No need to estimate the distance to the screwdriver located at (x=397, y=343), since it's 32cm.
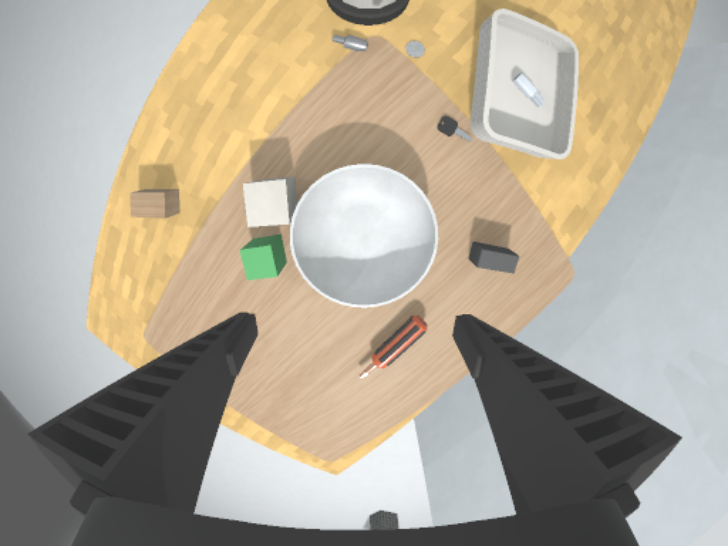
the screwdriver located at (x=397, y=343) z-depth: 32cm.
